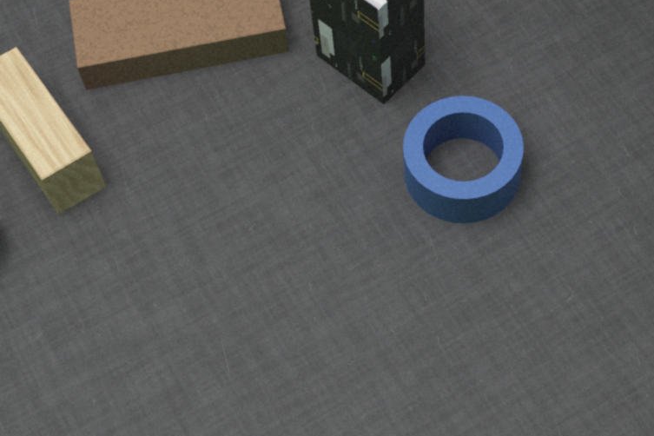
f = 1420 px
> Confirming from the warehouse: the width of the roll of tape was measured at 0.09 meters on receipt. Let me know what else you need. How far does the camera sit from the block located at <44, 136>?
approximately 1.07 meters
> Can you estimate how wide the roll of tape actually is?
0.09 meters
